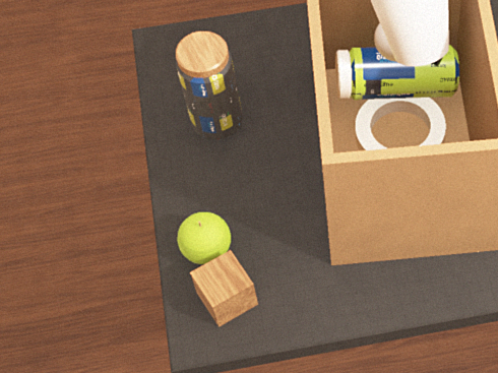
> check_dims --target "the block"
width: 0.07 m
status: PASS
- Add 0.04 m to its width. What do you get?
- 0.11 m
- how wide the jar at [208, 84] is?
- About 0.08 m
